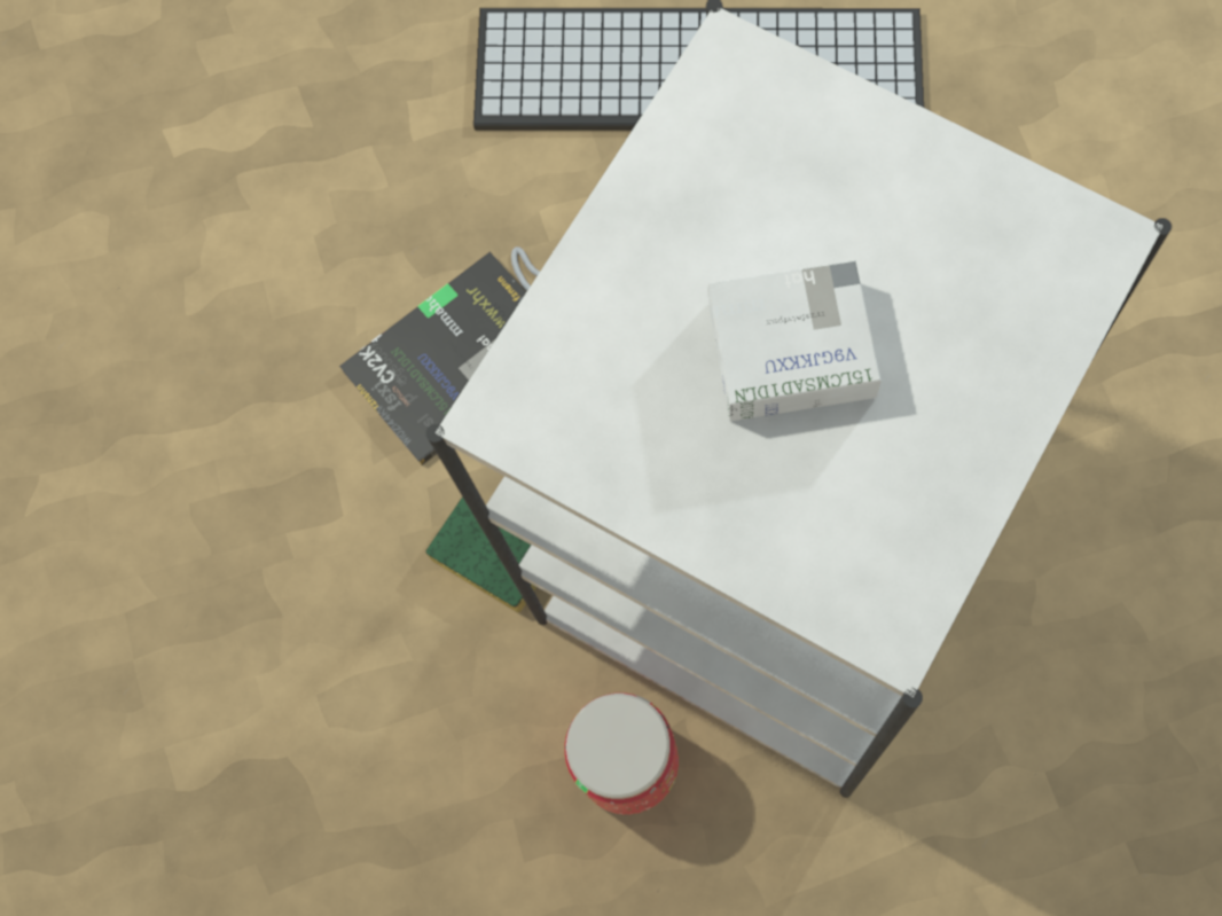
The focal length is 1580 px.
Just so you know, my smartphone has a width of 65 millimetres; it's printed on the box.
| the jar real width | 85 millimetres |
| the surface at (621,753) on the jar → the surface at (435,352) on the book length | 434 millimetres |
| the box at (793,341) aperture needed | 85 millimetres |
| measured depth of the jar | 1225 millimetres |
